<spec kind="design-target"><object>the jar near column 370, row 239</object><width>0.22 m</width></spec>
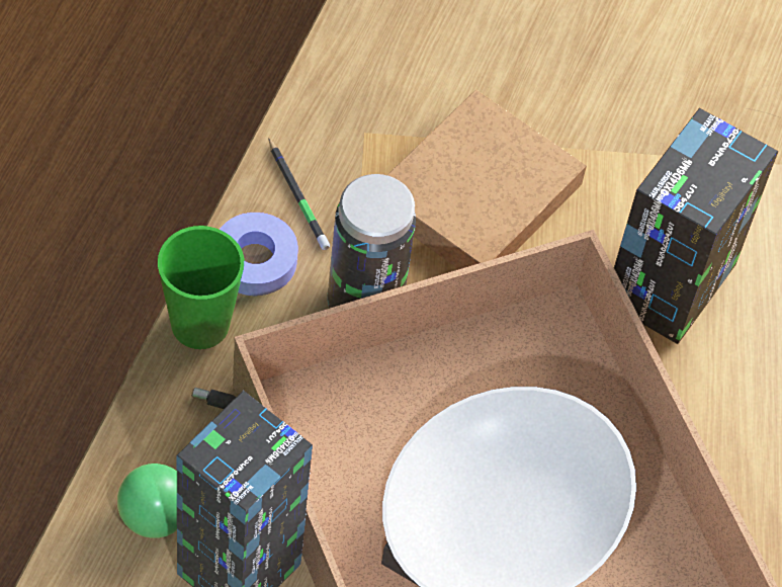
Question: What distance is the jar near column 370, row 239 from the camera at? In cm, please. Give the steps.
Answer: True span ≈ 6.0 cm
Opposite edges: (332, 239), (411, 246)
Span in the image = √((411 - 332)² + (246 - 239)²) = 79 px
Focal length ≈ 2410 px
Distance = focal length × true span / span in the image = 2410 × 6.0 / 79 = 183.0 cm
